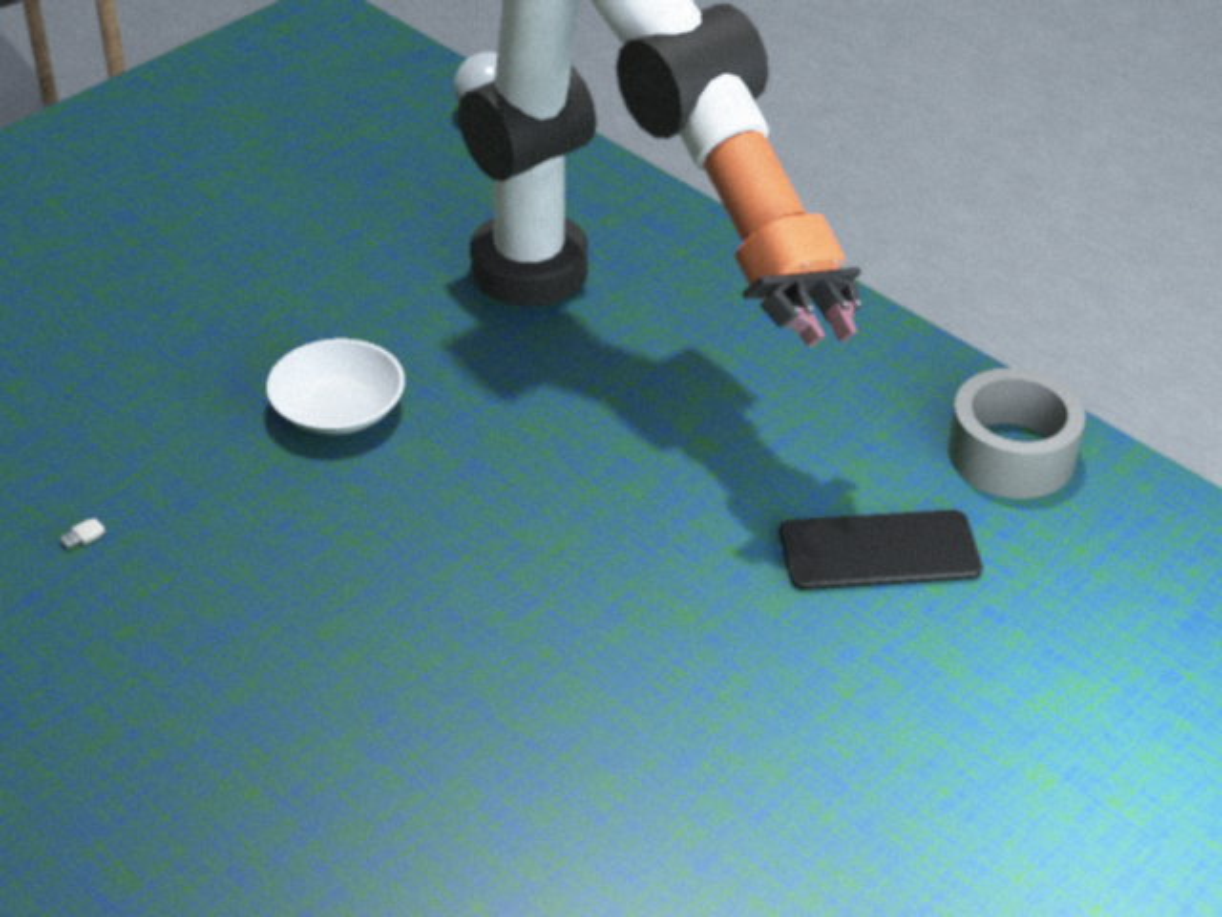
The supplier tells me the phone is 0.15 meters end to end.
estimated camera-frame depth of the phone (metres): 1.64
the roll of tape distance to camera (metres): 1.67
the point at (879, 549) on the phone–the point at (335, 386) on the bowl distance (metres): 0.48
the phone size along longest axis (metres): 0.15
